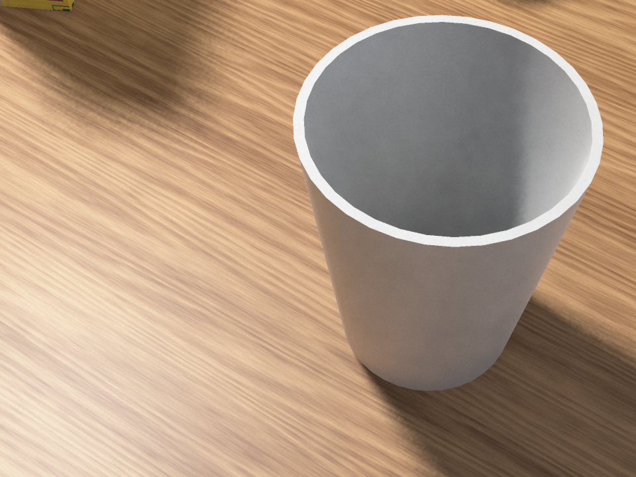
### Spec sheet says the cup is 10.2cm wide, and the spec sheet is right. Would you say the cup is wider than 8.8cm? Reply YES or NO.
YES

